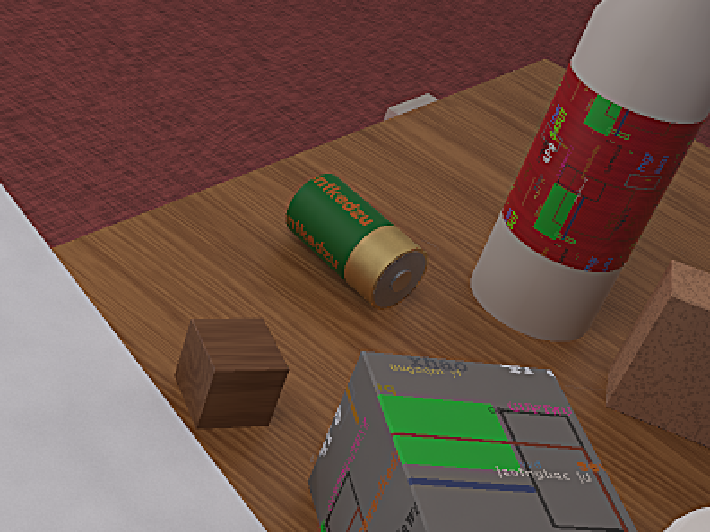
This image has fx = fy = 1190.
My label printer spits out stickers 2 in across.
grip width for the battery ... 1.3 in.
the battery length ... 2.7 in.
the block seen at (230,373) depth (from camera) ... 16.7 in.
